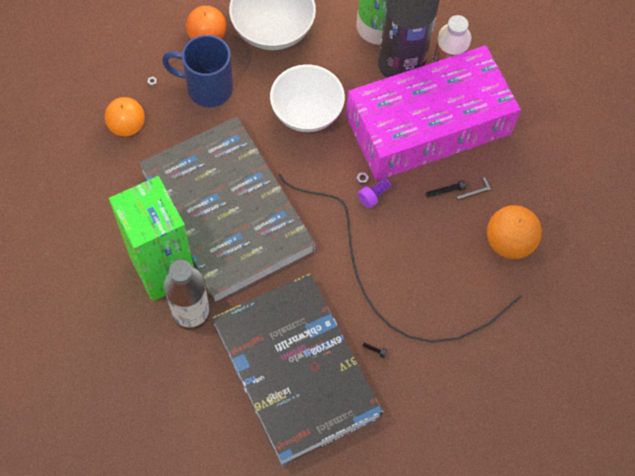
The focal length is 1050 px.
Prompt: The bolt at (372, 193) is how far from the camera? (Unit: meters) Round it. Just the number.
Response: 1.6

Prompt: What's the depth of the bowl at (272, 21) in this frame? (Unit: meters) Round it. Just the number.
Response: 1.7

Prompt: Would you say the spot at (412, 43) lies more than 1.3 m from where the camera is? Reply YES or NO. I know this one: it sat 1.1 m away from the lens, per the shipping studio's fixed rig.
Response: NO

